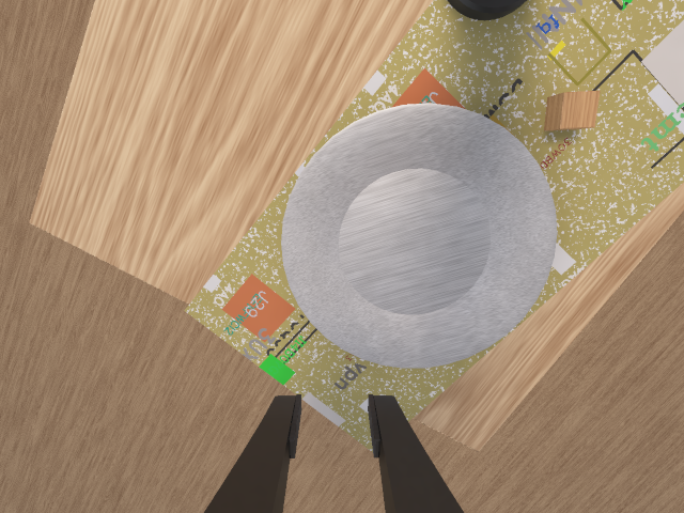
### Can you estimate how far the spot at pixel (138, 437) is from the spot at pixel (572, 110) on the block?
approximately 1730 mm

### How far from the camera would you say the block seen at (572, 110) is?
approximately 302 mm

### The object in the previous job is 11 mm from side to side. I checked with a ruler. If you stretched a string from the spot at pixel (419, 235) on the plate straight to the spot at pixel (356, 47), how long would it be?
approximately 184 mm

